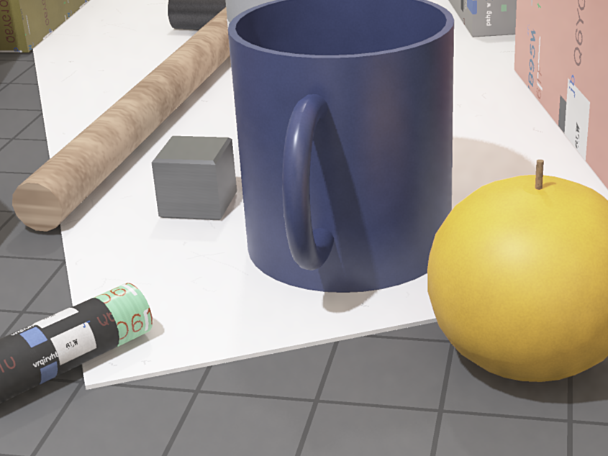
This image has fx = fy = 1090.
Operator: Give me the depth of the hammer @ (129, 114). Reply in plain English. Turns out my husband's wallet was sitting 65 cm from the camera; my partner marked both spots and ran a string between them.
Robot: Looks like 57.6 cm.
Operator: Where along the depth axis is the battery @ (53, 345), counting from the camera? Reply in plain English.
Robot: About 39.2 cm from the camera.
